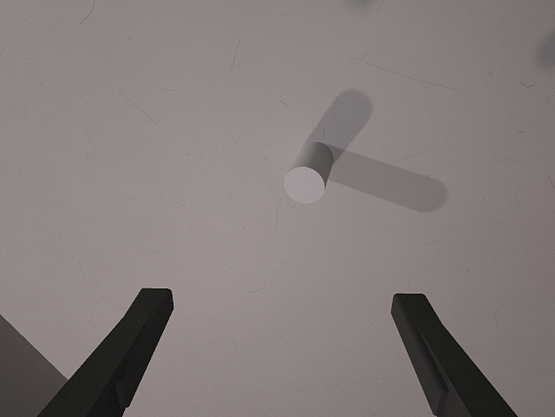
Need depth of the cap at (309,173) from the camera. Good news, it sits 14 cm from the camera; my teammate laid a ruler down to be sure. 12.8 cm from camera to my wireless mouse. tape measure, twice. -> 14 cm
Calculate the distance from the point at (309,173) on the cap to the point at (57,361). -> about 36 cm
